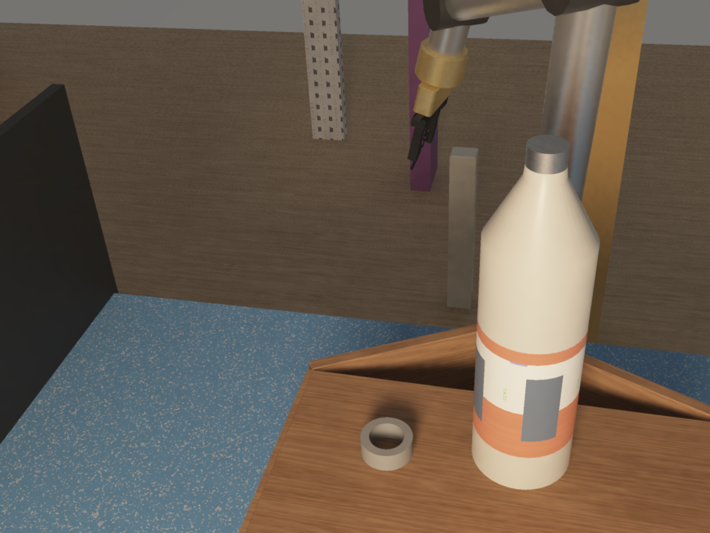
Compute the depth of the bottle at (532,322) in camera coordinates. It's 63.3 cm away.
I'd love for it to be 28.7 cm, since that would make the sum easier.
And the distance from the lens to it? Depth: 63.3 cm.
